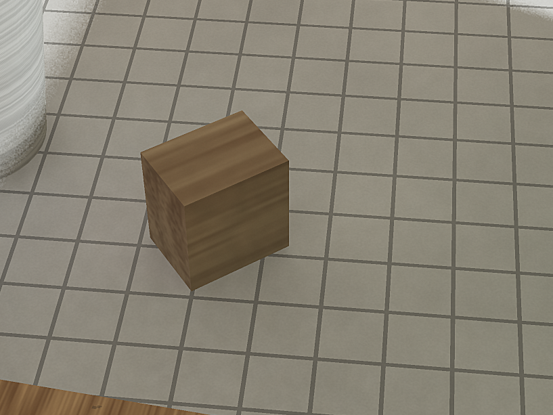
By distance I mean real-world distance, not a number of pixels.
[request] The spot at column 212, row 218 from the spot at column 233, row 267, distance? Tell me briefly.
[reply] Close to 2.5 cm.
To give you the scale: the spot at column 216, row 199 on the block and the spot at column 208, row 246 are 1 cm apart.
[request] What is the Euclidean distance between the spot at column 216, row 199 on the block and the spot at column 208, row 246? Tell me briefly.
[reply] 1 cm
